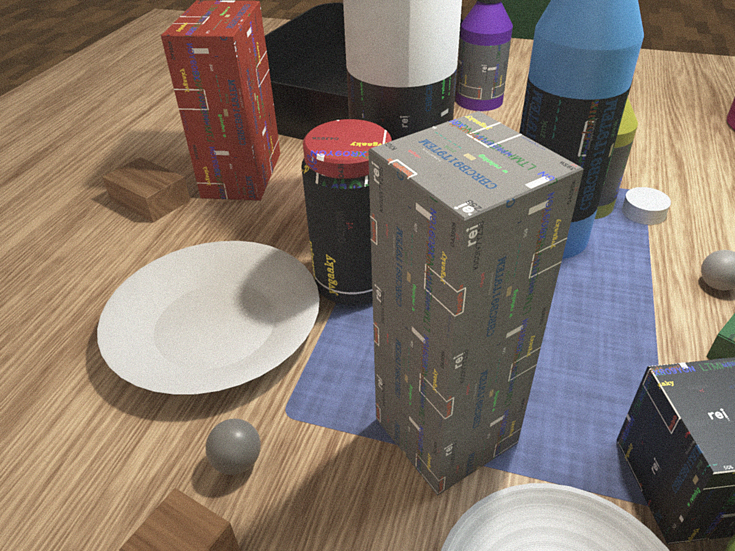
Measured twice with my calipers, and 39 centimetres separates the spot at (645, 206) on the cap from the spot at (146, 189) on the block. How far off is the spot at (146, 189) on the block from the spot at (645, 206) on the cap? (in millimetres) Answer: 390 mm.
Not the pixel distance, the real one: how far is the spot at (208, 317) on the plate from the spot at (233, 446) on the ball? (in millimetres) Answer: 122 mm.
